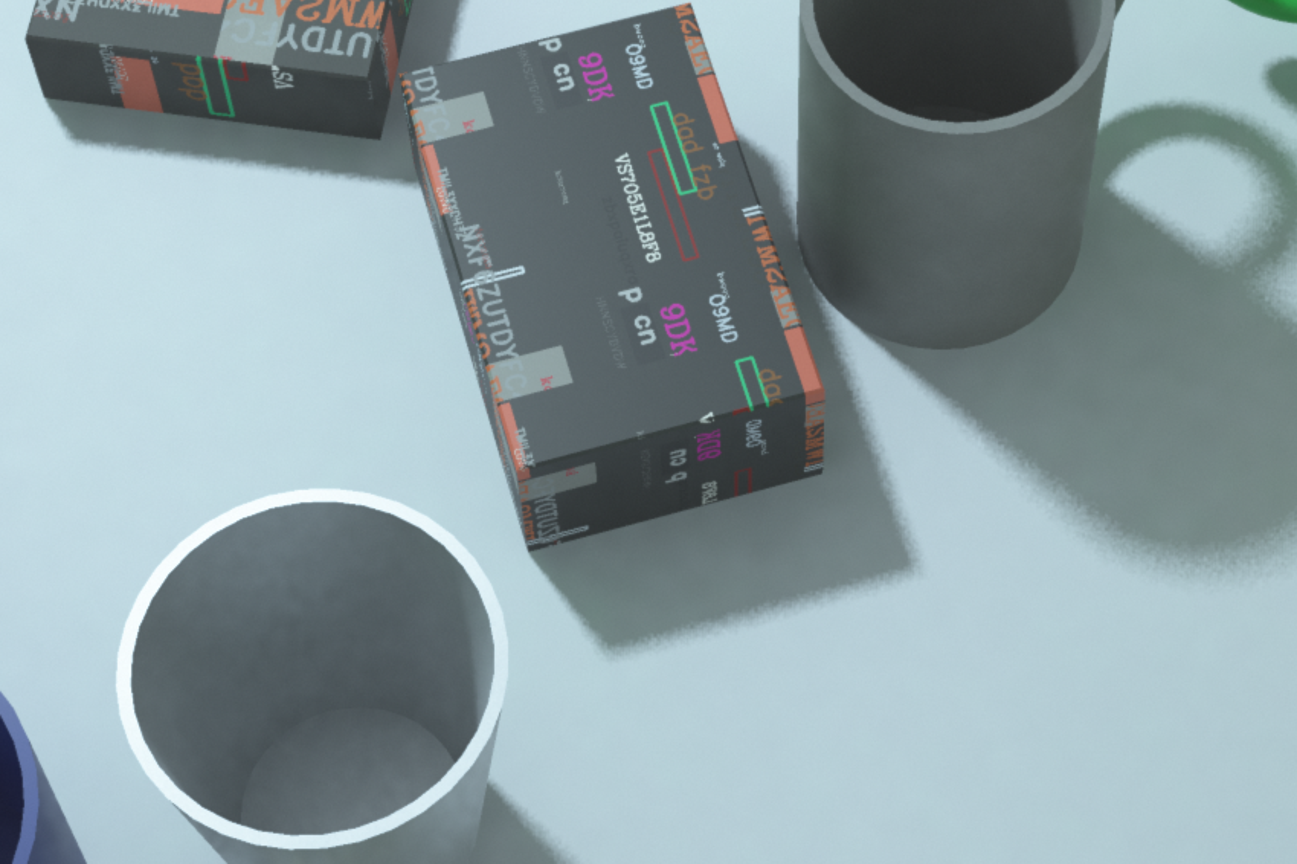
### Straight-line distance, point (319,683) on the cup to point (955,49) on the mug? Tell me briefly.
Straight line: 8.9 in.

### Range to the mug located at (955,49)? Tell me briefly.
35.8 in or so.

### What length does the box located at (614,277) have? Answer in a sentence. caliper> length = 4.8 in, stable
You said it's 4.8 in.

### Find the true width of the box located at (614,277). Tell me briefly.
3 in

